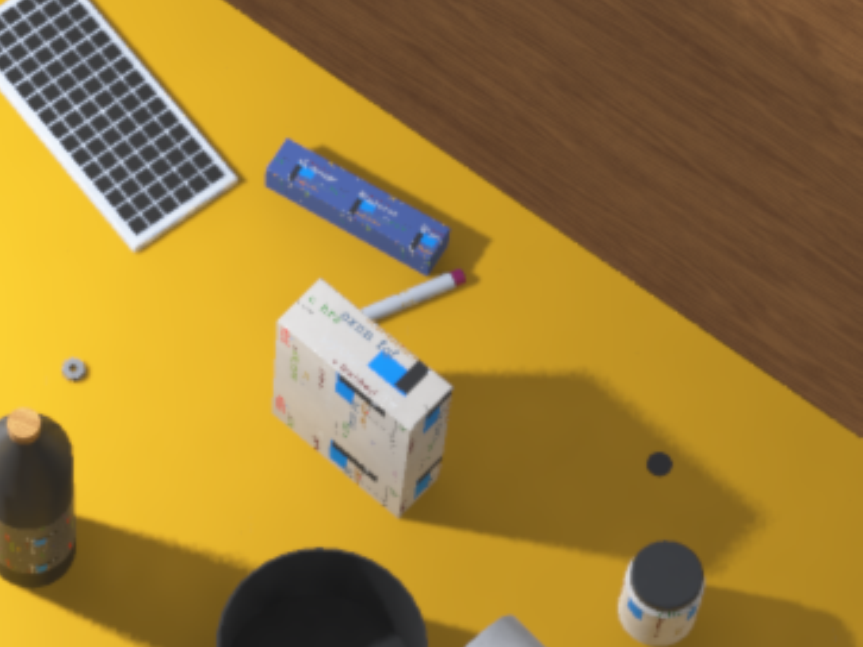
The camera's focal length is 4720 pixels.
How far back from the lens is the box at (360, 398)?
Roughly 4.44 m from the viewpoint.

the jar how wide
0.07 m

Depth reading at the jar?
It's roughly 4.47 m from the lens.

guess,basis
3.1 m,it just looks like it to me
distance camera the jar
About 4.47 m from the camera.

